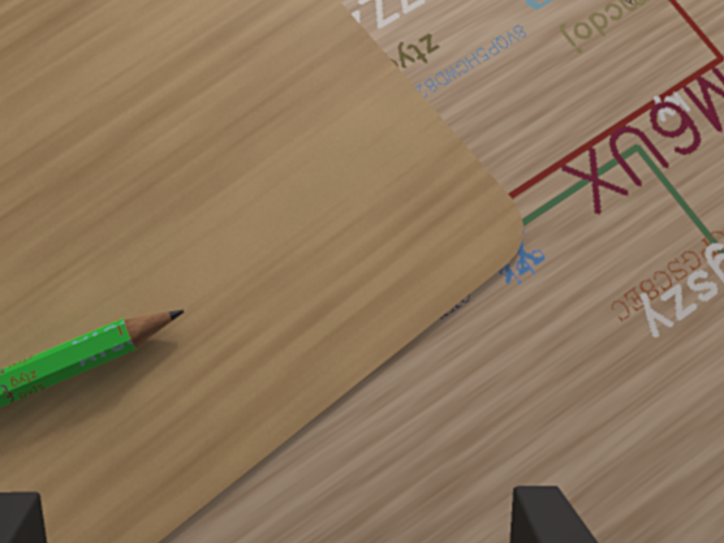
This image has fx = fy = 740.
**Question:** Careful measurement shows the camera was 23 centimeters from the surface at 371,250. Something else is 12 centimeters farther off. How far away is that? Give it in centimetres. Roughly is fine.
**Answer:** 35 centimeters

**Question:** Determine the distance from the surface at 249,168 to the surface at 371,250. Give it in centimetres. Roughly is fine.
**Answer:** 5 centimeters

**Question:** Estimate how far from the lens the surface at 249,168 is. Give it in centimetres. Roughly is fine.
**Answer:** 23 centimeters

